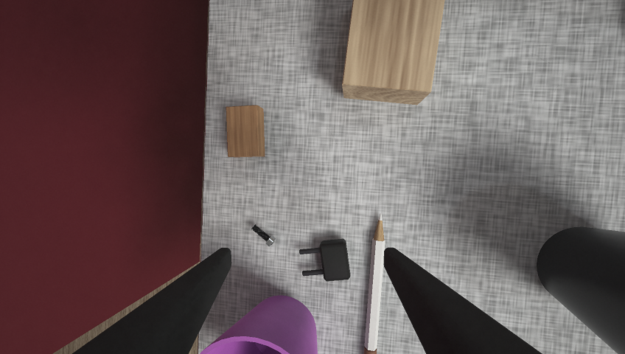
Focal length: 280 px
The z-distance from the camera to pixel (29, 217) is 42.9 centimetres.
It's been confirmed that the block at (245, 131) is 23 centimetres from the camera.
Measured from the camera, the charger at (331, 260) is 22.7 centimetres away.
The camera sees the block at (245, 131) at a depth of 23 centimetres.
